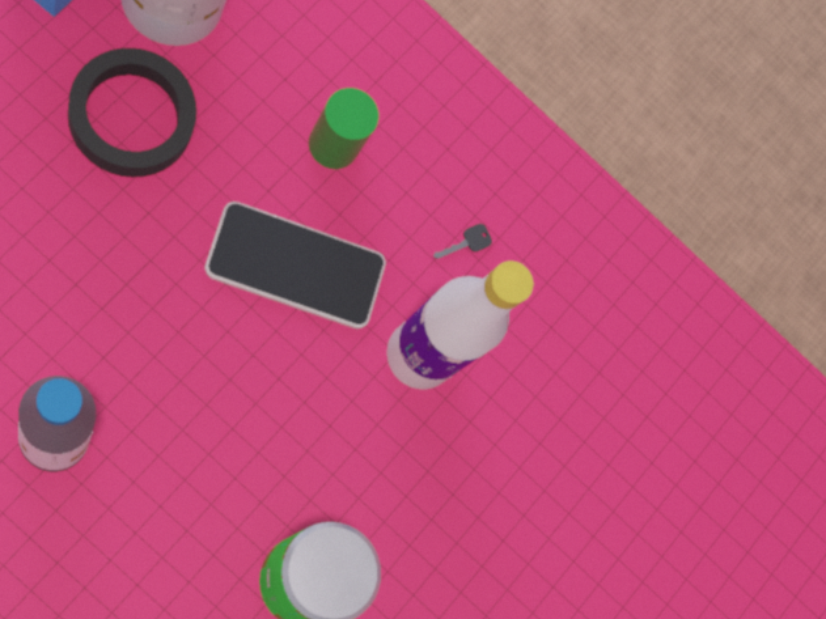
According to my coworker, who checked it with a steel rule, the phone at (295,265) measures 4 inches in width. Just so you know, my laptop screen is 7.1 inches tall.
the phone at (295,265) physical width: 4 inches
